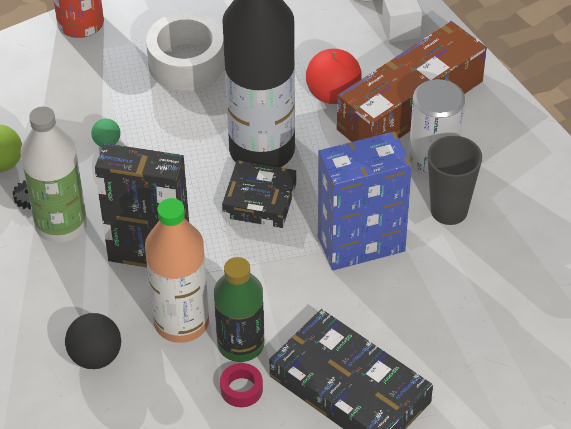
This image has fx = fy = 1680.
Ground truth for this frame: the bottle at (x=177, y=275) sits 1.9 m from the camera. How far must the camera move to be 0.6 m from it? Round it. 1.3 m
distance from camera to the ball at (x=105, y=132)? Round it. about 2.2 m
